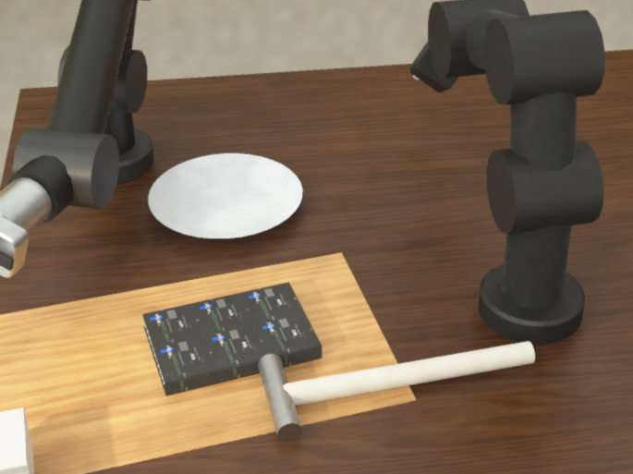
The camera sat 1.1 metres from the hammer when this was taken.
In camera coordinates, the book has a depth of 1.15 metres.
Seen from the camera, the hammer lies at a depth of 1.1 metres.
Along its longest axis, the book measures 0.16 metres.
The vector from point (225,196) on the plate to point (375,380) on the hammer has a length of 0.38 metres.
